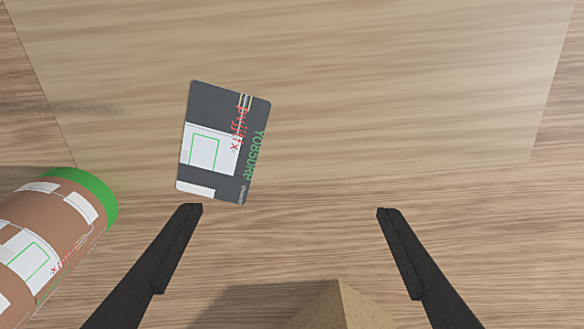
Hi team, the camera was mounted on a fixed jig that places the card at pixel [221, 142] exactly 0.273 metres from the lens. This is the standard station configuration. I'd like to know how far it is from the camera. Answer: 0.273 metres
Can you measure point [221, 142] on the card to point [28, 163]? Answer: Approx. 0.19 metres
